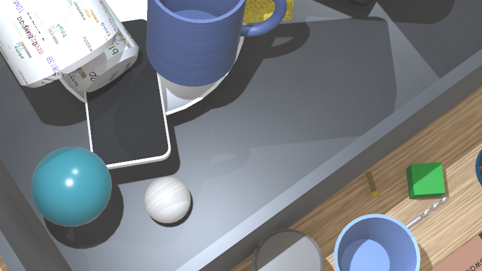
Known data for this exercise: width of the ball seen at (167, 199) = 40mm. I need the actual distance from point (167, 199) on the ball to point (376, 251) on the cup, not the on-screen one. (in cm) 19.3
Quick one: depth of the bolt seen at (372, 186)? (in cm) 84.7
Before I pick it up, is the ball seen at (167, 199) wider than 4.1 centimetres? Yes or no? No
